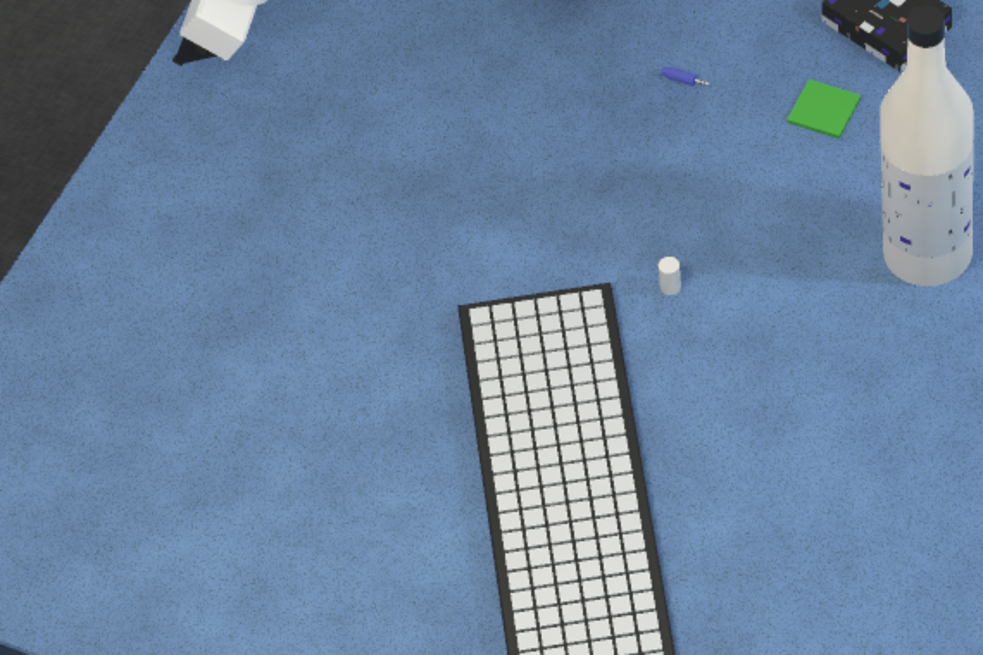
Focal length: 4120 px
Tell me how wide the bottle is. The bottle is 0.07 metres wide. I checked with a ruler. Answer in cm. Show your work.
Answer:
Physical span = 7.0 cm (as stated)
There's nothing to calculate: the width is 7.0 cm.
